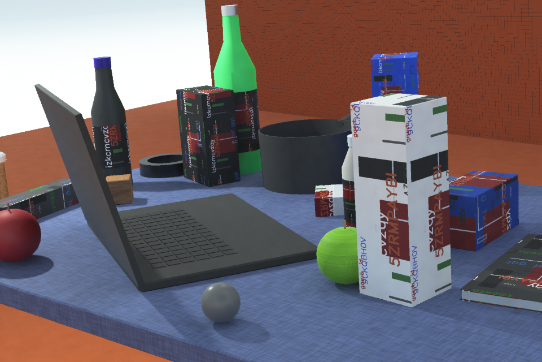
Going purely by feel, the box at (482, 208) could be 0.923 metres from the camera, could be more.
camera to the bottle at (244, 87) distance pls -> I'd say 1.64 metres.
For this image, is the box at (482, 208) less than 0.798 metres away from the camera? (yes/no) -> No
